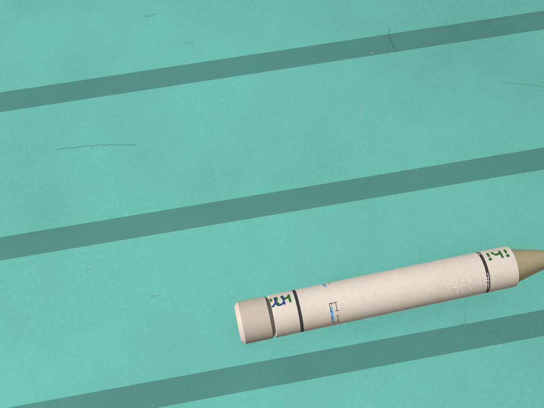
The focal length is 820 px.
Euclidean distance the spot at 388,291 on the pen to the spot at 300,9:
3.9 inches.
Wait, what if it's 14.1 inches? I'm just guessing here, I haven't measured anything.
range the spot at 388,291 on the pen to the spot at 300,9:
3.9 inches.
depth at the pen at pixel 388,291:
8.1 inches.
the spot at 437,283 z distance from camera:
8.2 inches.
